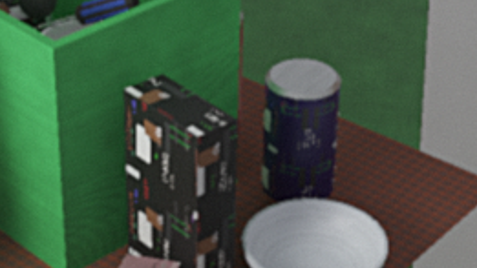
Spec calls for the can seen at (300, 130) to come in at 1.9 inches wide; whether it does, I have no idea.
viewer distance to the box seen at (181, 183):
41.6 inches
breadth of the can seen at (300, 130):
2.5 inches
